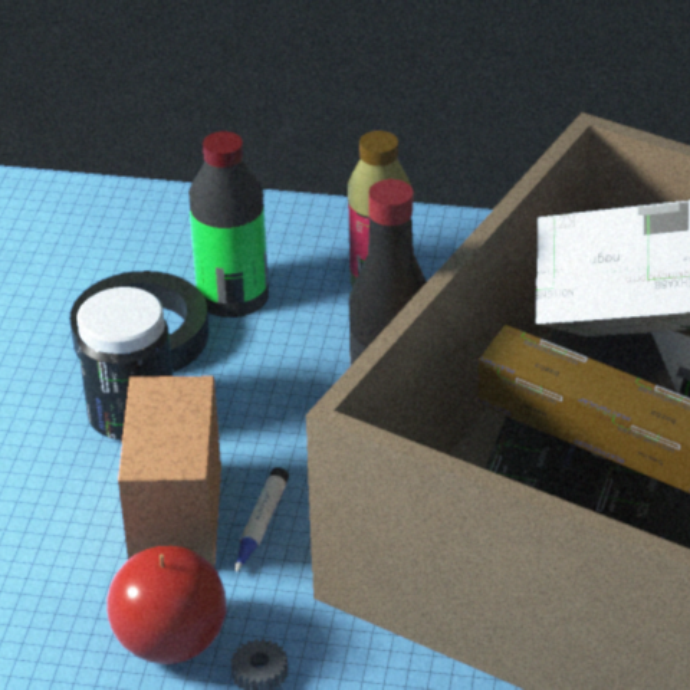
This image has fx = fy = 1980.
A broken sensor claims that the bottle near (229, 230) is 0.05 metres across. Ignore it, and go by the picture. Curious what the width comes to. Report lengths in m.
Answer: 0.06 metres
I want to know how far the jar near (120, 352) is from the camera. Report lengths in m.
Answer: 1.42 metres
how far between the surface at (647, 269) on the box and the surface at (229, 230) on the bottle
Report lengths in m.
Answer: 0.38 metres
